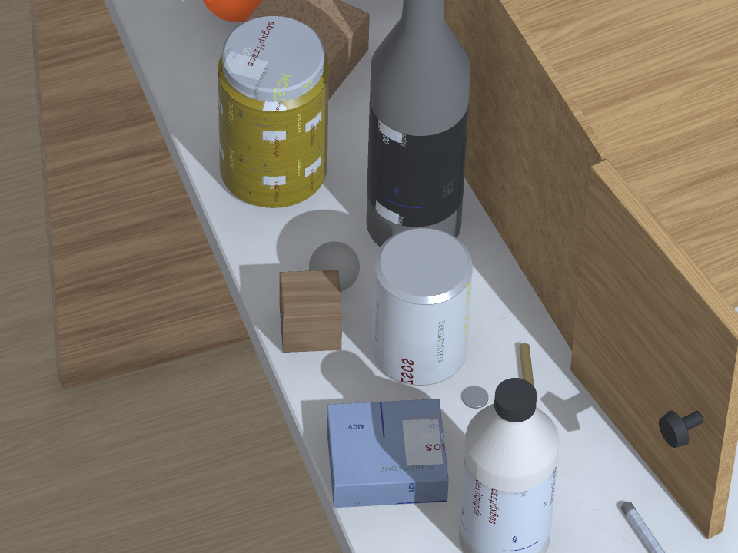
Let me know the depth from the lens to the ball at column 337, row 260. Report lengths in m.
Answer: 2.98 metres
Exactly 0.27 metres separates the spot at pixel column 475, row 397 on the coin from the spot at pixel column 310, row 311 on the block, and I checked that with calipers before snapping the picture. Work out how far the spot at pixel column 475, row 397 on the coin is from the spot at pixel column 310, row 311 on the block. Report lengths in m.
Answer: 0.27 metres
